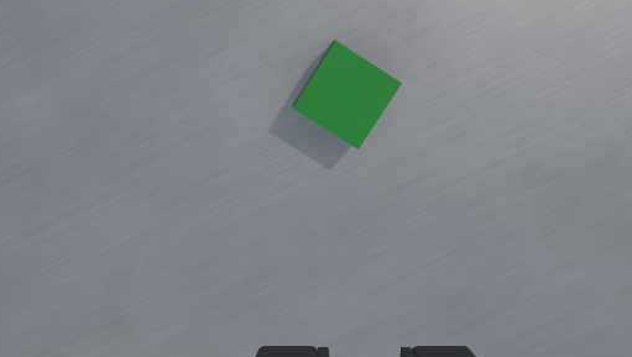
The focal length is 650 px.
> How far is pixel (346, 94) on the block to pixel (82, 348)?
Pixel (346, 94) on the block and pixel (82, 348) are 23.8 cm apart.
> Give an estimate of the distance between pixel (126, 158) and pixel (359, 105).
Between pixel (126, 158) and pixel (359, 105), the distance is 14.8 cm.
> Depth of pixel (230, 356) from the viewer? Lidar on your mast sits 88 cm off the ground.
The depth at pixel (230, 356) is 43.1 cm.
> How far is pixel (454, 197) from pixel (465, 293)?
Measured in 3D, the distance from pixel (454, 197) to pixel (465, 293) is 6.5 cm.
